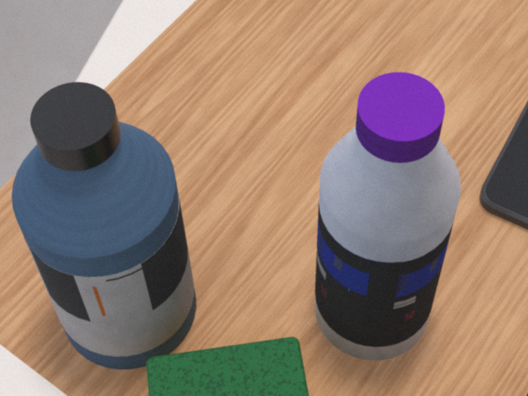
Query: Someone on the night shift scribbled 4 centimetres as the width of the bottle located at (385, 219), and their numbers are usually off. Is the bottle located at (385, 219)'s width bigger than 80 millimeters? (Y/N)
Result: N
